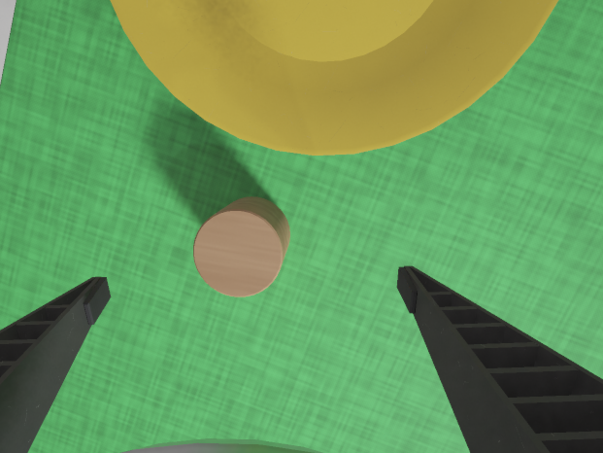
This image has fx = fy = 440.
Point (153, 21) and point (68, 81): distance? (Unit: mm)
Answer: 67 mm
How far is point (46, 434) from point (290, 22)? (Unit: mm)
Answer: 306 mm
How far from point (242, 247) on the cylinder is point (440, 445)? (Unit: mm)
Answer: 185 mm
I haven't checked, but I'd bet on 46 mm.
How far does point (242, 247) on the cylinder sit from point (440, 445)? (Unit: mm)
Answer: 185 mm
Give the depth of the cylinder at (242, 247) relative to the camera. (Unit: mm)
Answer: 211 mm
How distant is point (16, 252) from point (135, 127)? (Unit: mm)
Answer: 112 mm
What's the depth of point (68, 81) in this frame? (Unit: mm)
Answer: 248 mm
